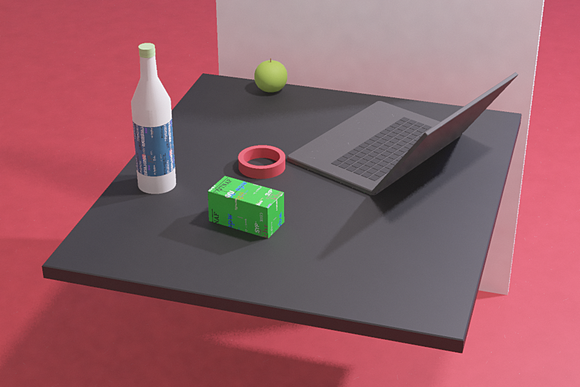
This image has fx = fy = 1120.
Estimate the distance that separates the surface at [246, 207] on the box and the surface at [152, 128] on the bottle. 0.25 m.
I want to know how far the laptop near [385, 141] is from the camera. 2.38 m.
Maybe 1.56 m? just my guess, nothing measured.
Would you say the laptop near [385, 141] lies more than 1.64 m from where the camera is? Yes.
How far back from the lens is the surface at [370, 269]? 2 m.
